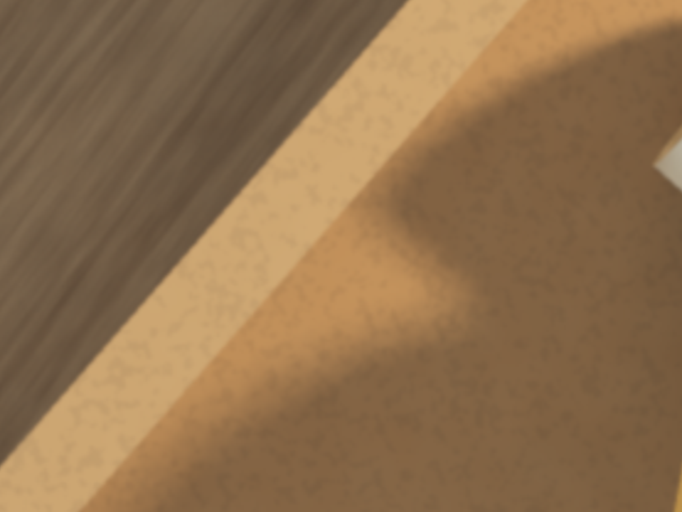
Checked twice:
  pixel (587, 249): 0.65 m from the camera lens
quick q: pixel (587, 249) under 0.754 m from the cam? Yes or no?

yes

